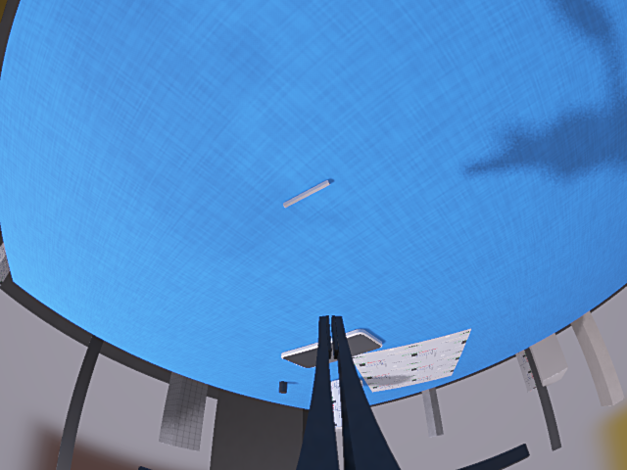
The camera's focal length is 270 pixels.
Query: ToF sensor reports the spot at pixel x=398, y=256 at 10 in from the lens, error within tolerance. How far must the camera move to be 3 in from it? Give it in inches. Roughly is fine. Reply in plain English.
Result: That would be 7 in.
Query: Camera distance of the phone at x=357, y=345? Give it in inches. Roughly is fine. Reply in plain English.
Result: That's 15 in.
